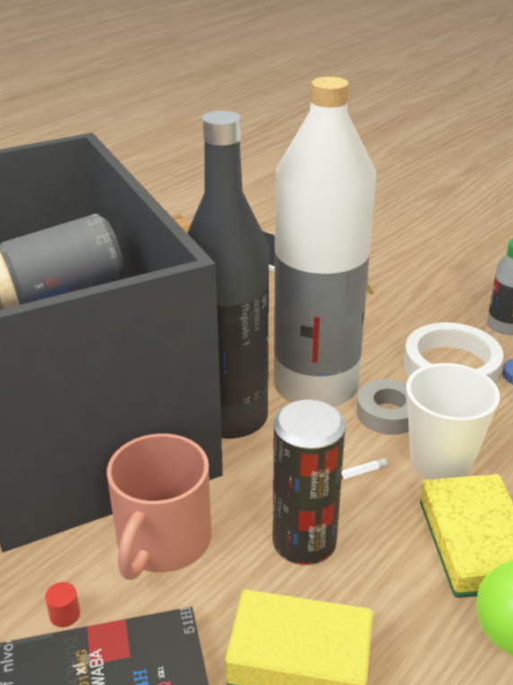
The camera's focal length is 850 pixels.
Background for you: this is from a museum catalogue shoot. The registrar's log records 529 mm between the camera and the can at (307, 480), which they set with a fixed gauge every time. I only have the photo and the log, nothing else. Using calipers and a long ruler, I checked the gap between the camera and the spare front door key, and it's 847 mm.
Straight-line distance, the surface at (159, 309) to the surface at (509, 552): 277 mm.
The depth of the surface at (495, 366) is 729 mm.
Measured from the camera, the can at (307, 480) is 529 mm away.
